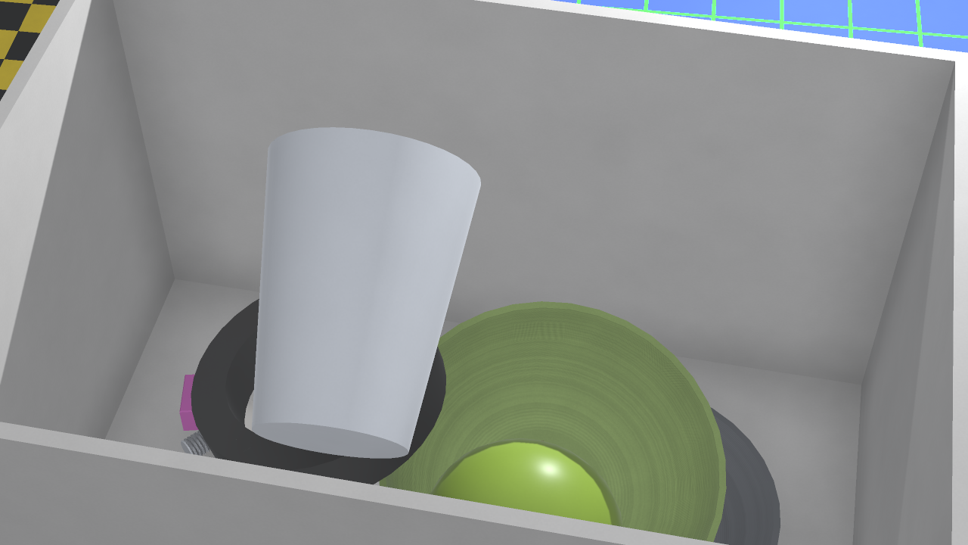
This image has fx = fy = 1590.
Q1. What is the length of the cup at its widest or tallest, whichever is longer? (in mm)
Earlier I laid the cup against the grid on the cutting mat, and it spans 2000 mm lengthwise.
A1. Roughly 128 mm. The 2000 mm figure must have the wrong number or unit.

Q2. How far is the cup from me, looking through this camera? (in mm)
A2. about 591 mm

